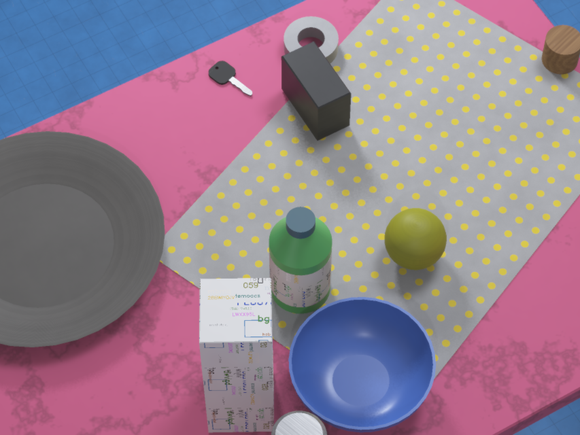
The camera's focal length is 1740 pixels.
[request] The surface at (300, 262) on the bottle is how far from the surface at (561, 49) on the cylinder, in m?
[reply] 0.44 meters
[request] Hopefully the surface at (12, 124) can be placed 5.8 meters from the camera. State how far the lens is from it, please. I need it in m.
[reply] 3.09 meters
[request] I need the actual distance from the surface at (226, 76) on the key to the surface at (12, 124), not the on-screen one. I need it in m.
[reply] 1.15 meters
